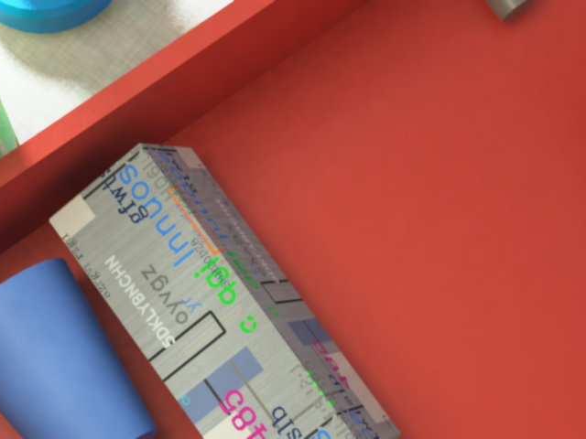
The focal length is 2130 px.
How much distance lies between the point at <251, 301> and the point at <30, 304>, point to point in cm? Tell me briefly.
My estimate is 11.8 cm.

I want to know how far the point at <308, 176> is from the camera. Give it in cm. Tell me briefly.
It's about 121.7 cm away.

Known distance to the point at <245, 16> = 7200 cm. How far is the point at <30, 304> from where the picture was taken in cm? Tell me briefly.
Estimated at 111.8 cm.

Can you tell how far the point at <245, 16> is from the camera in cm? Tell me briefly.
Roughly 111.6 cm. The 7200 cm figure must have the wrong number or unit.

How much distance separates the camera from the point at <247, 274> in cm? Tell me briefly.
112 cm.

